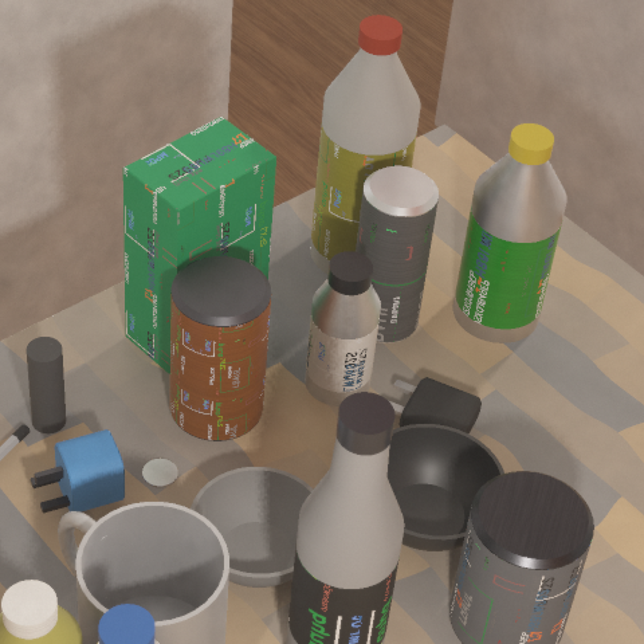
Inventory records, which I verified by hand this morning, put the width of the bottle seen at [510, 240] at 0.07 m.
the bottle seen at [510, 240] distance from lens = 1.3 m
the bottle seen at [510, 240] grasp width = 0.07 m
